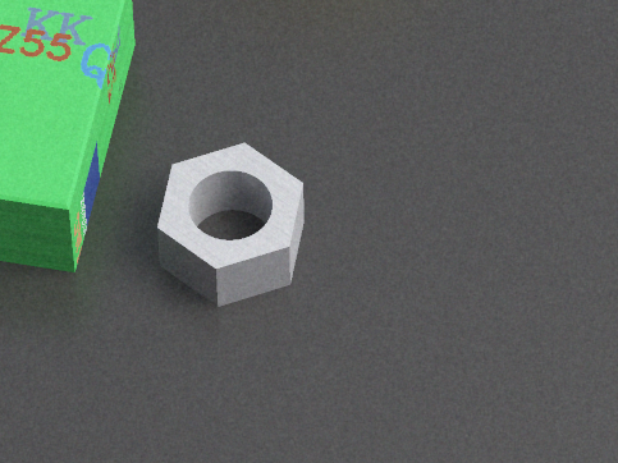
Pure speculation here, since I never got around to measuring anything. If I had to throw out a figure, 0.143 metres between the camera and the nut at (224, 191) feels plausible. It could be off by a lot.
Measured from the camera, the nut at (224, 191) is 1.151 metres away.
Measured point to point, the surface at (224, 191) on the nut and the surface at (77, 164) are 0.04 metres apart.
